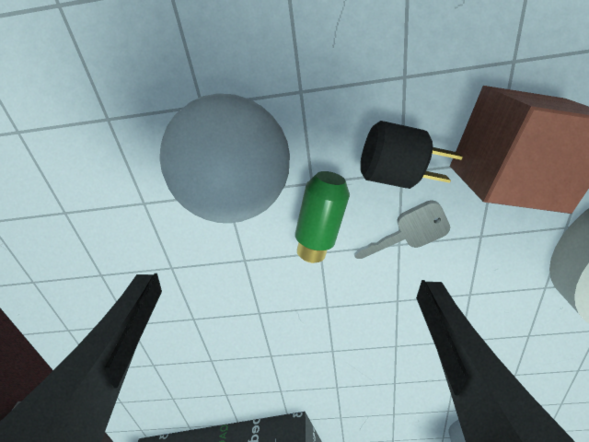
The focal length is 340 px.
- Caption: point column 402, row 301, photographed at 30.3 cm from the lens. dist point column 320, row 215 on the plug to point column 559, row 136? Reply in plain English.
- The vector from point column 320, row 215 on the plug to point column 559, row 136 has a length of 13.1 cm.
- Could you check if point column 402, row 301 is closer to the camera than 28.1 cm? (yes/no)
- No.
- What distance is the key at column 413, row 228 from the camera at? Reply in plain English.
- The camera sees the key at column 413, row 228 at a depth of 25.6 cm.
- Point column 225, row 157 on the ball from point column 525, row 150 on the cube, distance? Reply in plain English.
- Between point column 225, row 157 on the ball and point column 525, row 150 on the cube, the distance is 15 cm.
